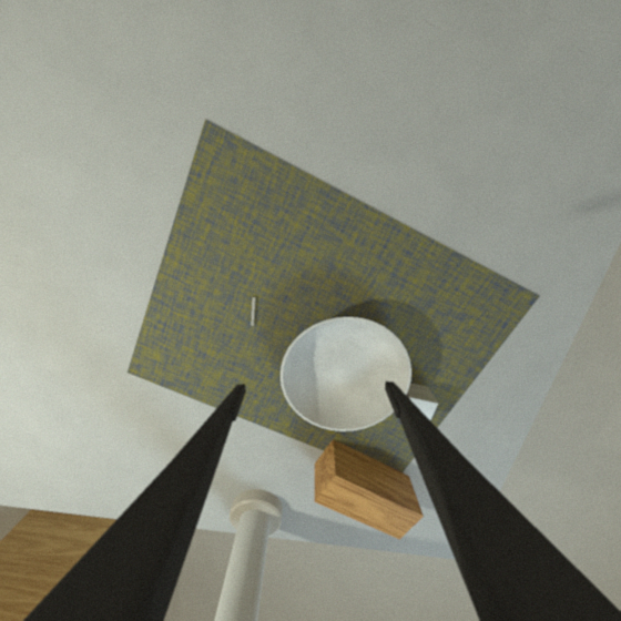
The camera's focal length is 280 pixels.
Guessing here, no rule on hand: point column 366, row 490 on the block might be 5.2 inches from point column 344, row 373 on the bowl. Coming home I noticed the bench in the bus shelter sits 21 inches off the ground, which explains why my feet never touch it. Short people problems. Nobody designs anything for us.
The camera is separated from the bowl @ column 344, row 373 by 16 inches.
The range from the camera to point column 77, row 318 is 15.4 inches.
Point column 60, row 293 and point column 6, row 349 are 5.3 inches apart.
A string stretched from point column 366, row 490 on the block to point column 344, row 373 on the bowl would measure 6.4 inches.
